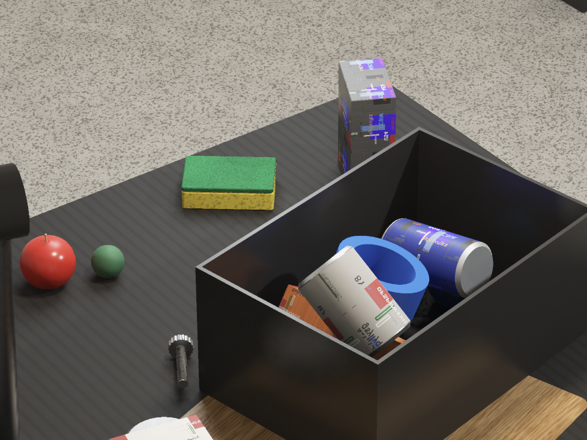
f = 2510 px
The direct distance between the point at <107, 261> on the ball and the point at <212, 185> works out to 0.2 m.
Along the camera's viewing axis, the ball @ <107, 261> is 2.97 m out.
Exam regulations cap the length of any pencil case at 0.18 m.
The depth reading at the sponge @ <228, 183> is 3.11 m.
